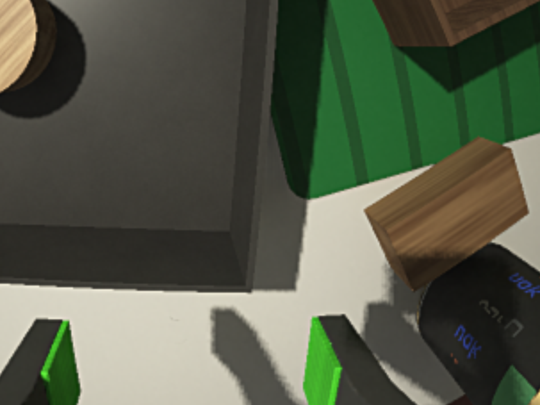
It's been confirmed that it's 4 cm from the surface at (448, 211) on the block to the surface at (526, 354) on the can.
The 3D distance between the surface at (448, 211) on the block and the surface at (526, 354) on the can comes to 4 cm.
